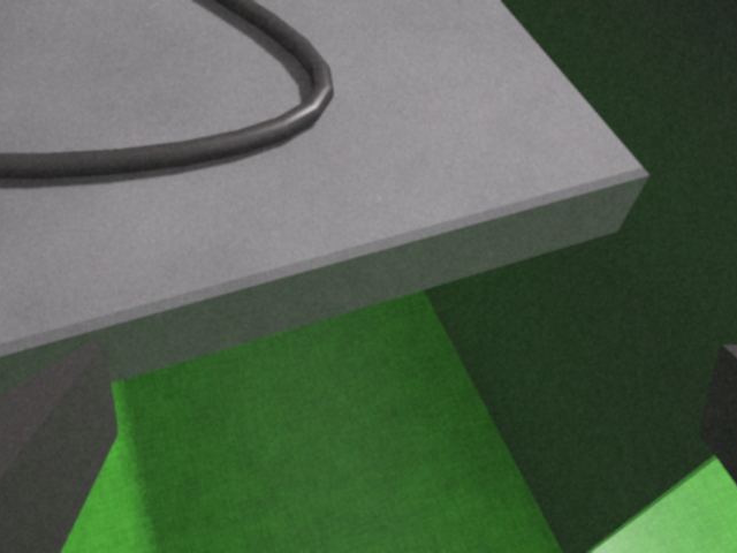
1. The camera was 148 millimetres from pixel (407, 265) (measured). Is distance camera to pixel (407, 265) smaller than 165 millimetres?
Yes.
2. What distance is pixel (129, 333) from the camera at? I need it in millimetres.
Around 129 millimetres.
